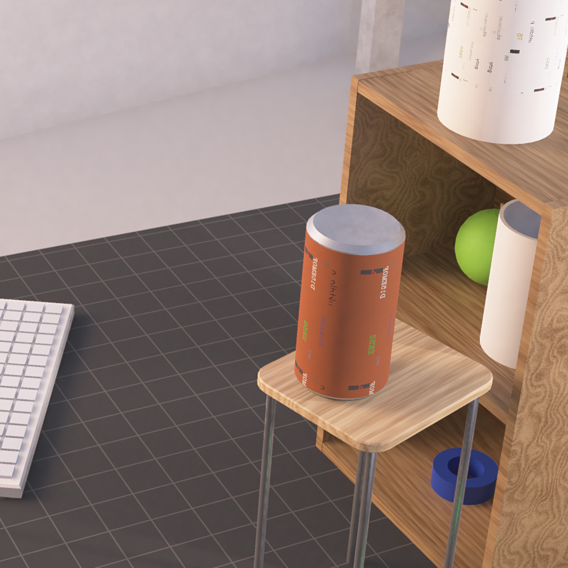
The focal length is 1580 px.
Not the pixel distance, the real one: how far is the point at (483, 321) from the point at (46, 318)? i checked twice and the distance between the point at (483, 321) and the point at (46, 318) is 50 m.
Roughly 50 cm. The 50 m figure must have the wrong number or unit.
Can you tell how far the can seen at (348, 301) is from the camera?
104 cm
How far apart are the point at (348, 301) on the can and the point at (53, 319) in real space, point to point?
58 cm
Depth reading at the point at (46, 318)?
155 cm
